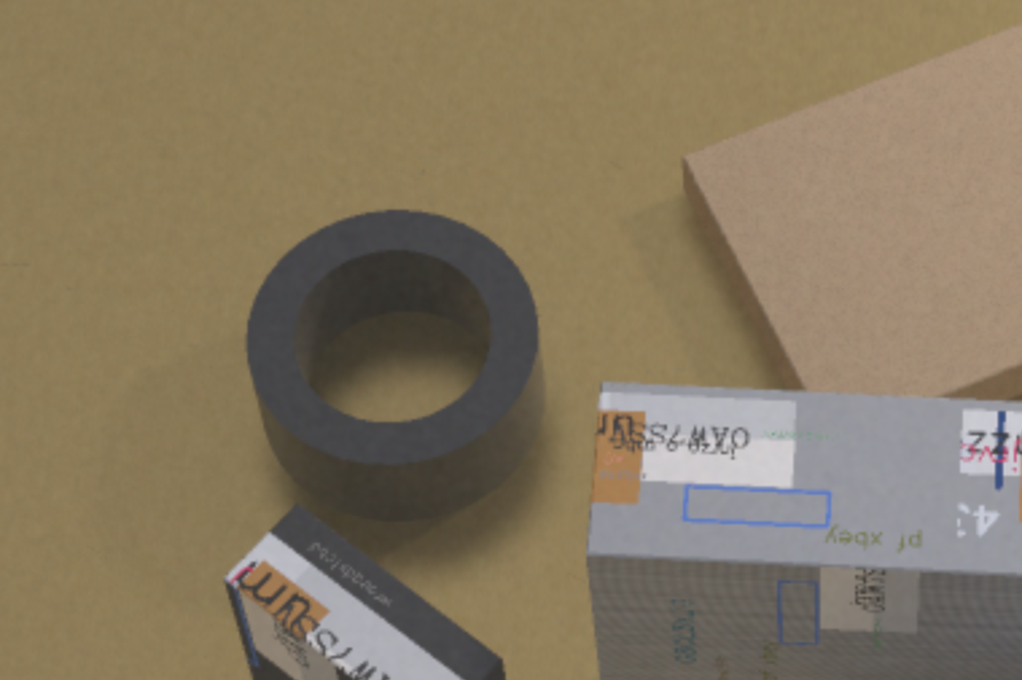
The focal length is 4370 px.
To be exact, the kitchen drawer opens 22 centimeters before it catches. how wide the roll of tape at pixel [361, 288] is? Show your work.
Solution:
Distance ≈ 167.4 cm
Opposite edges: (253, 383), (539, 348)
Apparent size = sqrt((539 - 253)^2 + (383 - 348)^2) = 288 px
Real size = distance * apparent size / focal length = 167.4 * 288 / 4370 = 11.0 cm
